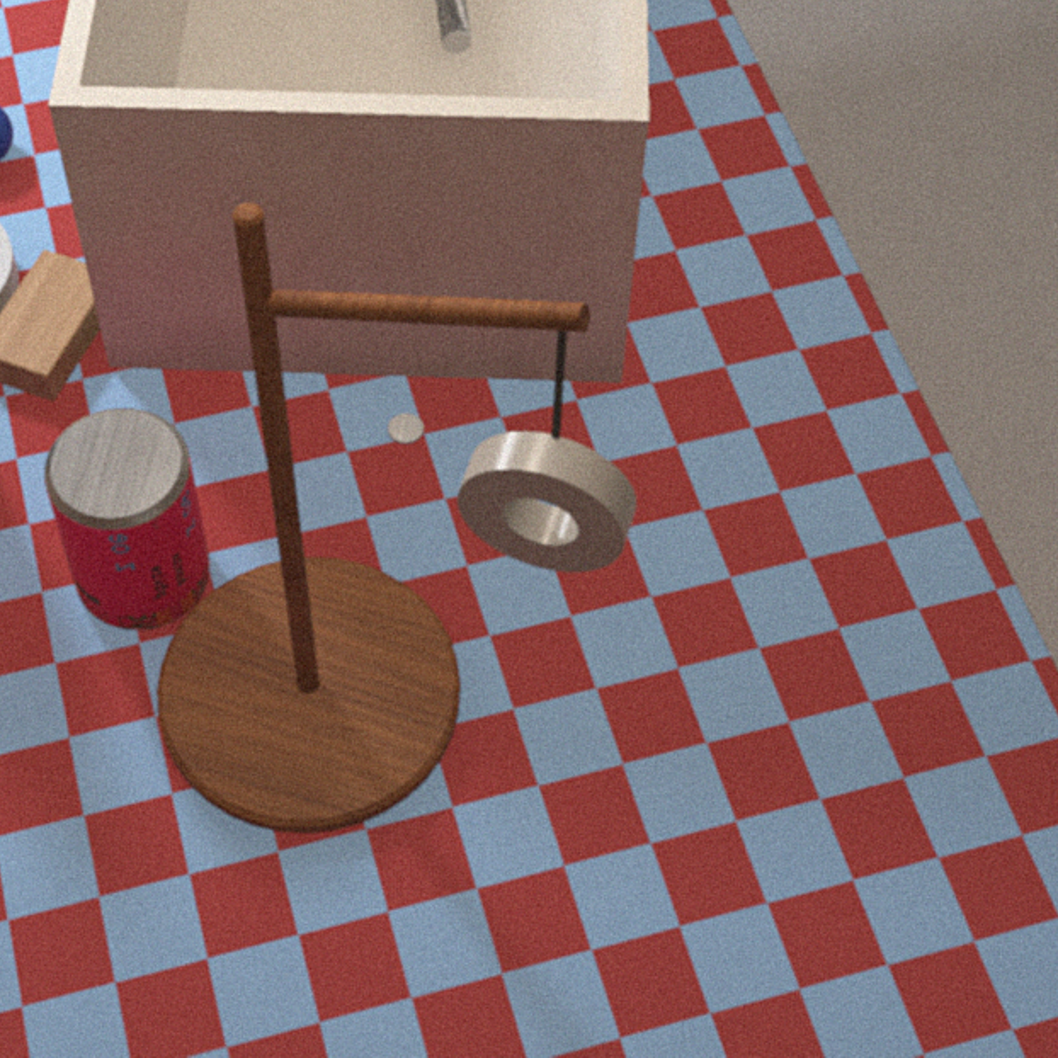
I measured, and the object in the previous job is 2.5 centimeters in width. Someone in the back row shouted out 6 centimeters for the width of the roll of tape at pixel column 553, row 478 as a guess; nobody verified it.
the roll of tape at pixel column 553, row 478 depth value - 83 centimeters
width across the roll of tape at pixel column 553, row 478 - 7 centimeters
